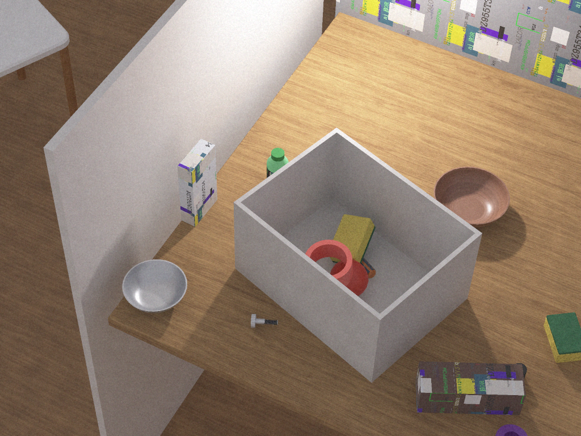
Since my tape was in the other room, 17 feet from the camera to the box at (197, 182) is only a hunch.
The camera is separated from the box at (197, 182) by 9 feet.
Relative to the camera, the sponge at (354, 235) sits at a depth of 9 feet.
